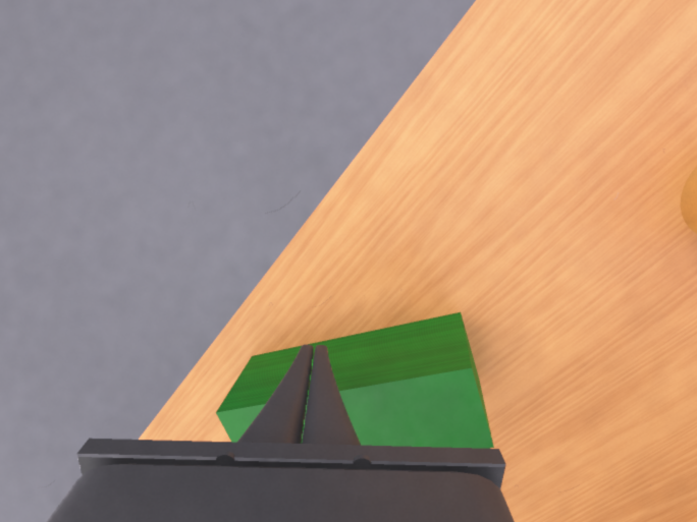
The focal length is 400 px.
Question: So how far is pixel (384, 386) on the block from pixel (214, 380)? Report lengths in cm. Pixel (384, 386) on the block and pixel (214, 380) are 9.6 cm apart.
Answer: 9.6

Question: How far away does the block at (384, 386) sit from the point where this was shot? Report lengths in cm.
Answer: 13.4

